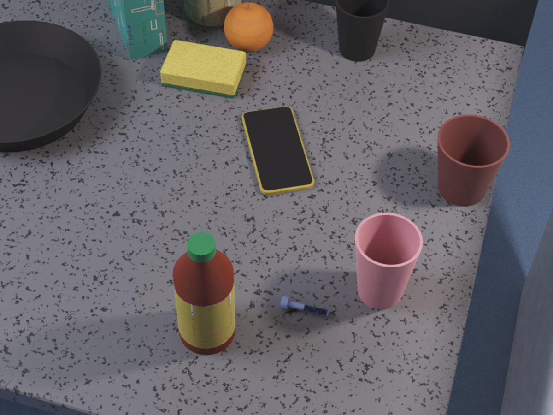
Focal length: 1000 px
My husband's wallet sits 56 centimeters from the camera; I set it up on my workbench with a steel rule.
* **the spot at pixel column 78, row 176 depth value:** 132.3 centimeters
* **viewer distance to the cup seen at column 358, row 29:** 141 centimeters
